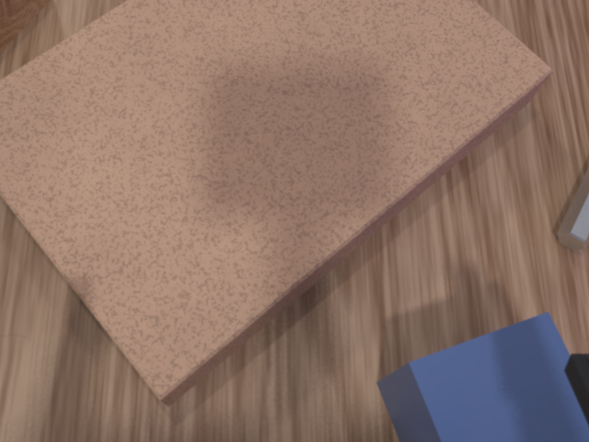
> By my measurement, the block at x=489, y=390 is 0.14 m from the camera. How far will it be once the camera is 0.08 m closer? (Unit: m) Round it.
0.06 m
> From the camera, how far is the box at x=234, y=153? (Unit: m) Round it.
About 0.17 m
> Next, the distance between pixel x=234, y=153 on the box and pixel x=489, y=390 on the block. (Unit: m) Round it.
About 0.09 m
